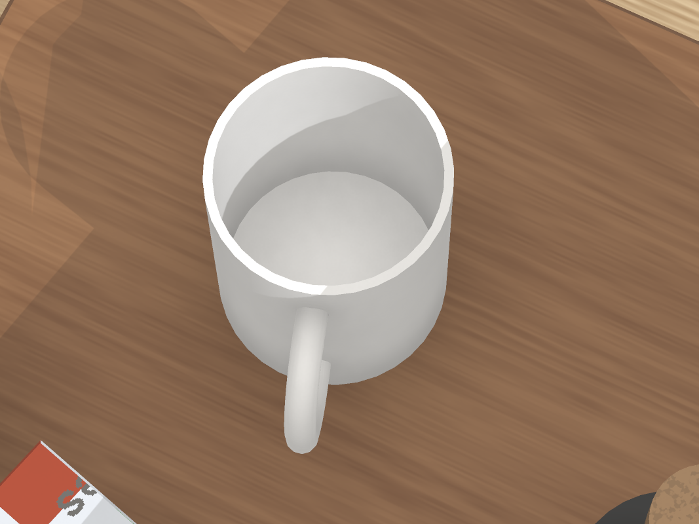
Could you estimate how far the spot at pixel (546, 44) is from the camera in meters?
~1.094 m
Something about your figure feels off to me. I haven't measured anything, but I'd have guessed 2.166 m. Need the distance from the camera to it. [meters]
~1.094 m
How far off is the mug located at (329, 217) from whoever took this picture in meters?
~1.072 m
